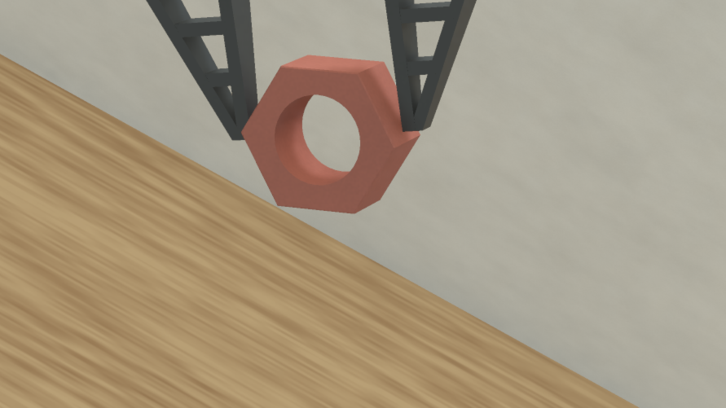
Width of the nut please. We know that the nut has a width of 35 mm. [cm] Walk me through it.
True size ≈ 3.5 cm (from the question)
There's nothing to calculate: the width is 3.5 cm.
